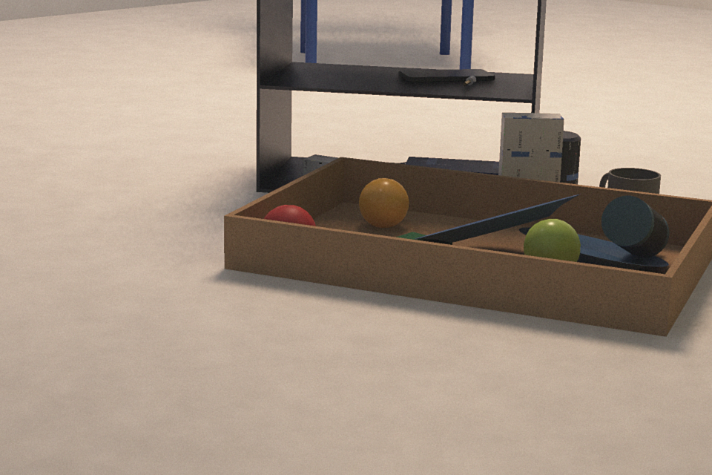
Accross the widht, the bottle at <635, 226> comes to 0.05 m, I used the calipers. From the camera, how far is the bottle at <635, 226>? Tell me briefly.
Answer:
1.4 m.
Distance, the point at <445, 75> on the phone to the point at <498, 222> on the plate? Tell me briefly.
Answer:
Straight line: 0.44 m.
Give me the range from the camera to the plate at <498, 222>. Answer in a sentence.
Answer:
The depth is 1.38 m.
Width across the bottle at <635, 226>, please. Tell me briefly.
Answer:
0.05 m wide.
